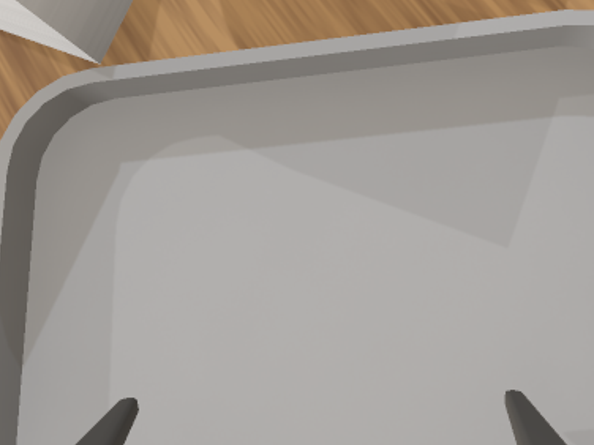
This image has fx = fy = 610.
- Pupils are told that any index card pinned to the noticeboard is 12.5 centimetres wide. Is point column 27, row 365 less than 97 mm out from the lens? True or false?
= False
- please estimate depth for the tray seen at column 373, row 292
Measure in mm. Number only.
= 138
